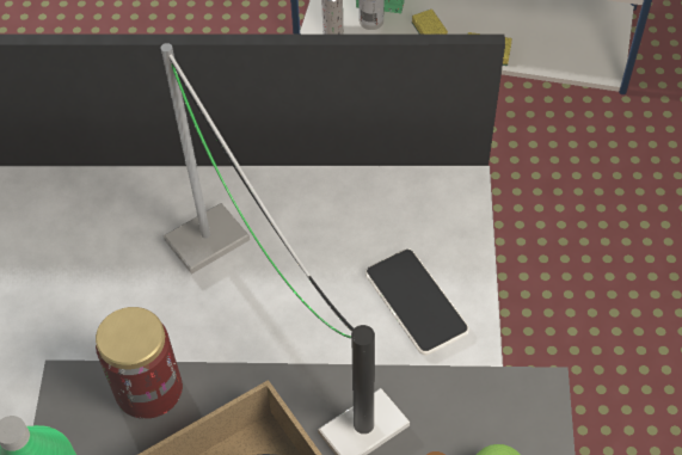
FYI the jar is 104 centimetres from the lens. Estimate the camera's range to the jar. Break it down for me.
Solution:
Depth ≈ 104.0 cm (from the question)
Answer: 104.0 cm
